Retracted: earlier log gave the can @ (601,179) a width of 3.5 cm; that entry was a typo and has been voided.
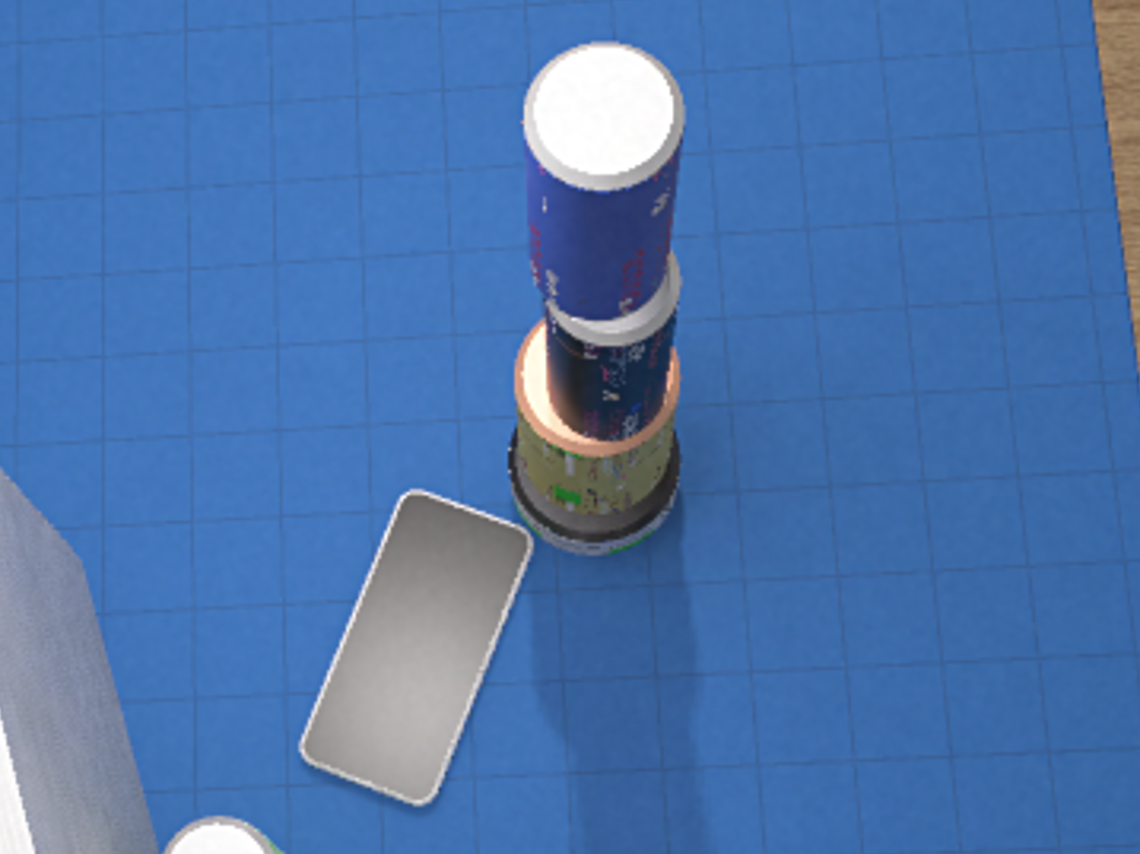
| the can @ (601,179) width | 4.8 cm |
